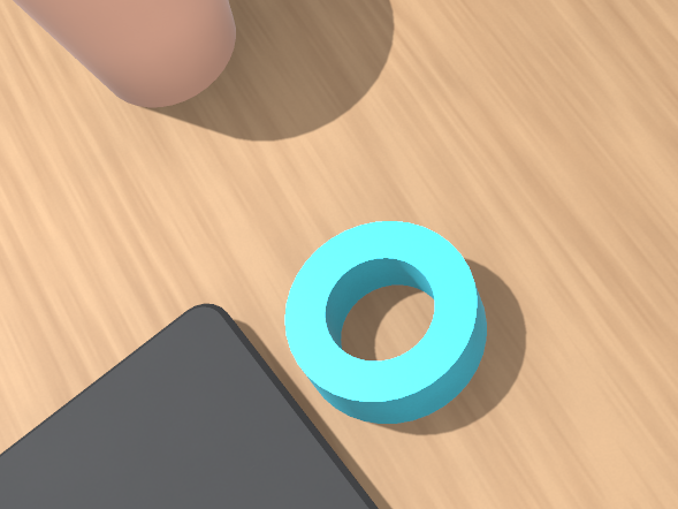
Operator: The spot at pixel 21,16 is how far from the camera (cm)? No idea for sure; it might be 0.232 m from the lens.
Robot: Estimated at 49.4 centimeters.
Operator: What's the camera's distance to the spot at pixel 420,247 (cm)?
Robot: Roughly 39.2 centimeters.
